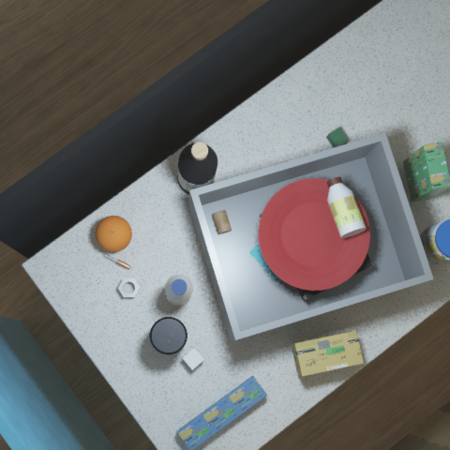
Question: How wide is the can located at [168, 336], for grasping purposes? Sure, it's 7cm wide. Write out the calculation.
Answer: Physical size ≈ 7.0 cm (from the question)
There's nothing to calculate: the width is 7.0 cm.
